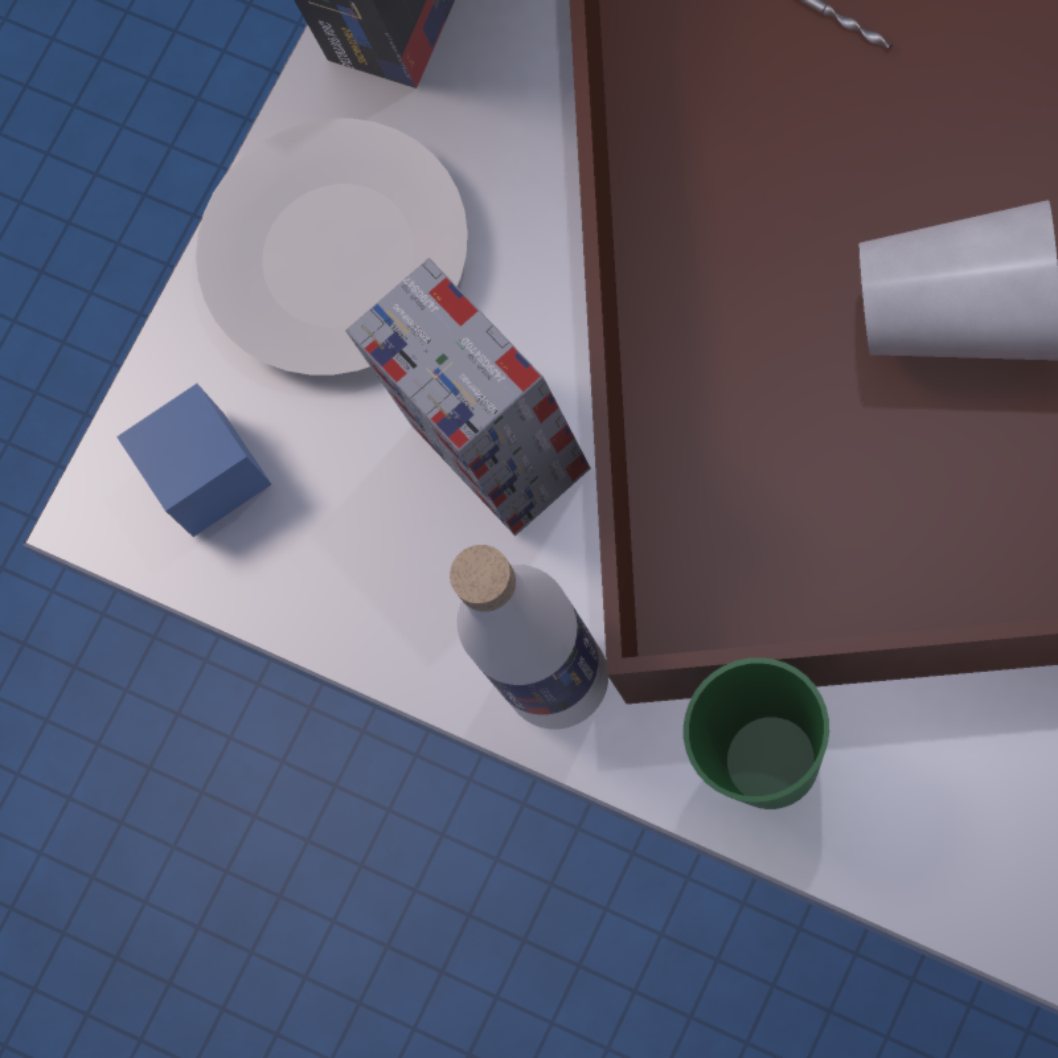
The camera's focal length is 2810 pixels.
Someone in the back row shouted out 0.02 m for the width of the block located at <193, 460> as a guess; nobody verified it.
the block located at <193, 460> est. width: 0.06 m
